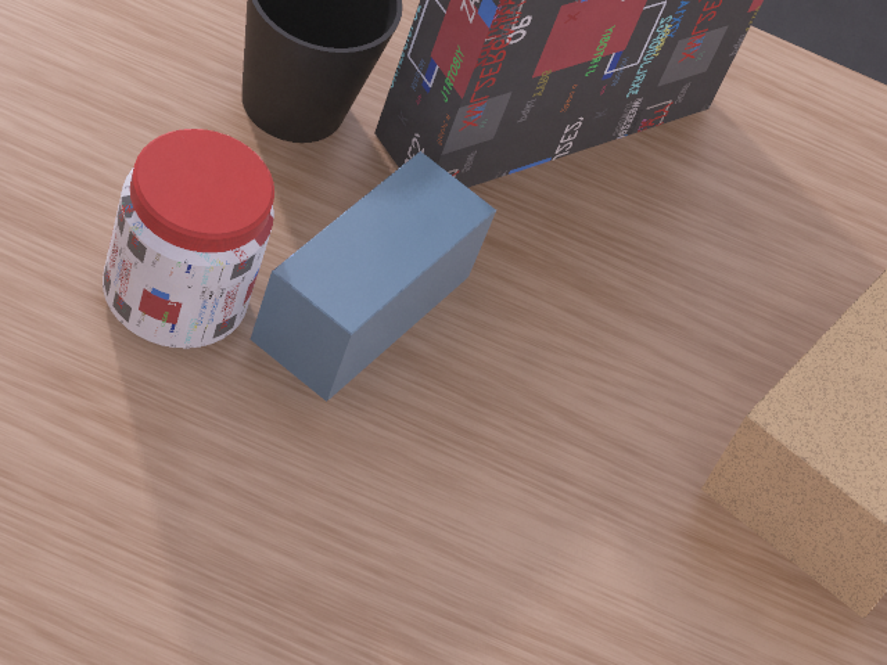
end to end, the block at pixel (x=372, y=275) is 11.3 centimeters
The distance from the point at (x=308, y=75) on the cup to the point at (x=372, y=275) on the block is 10.9 centimeters.
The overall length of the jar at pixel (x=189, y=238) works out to 9.2 centimeters.
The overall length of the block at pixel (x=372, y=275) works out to 11.3 centimeters.
